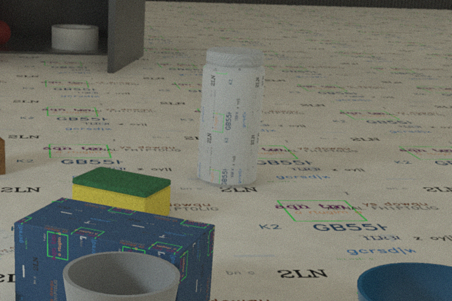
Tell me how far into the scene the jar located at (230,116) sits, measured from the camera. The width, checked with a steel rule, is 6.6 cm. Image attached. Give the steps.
True size = 6.6 cm, as given
Opposite edges: (200, 115), (260, 119)
Size in the image = sqrt((260 - 200)^2 + (119 - 115)^2) = 60 px
Focal length: about 830 px
Depth = focal length * true size / size in the image = 830 * 6.6 / 60 = 91.3 cm
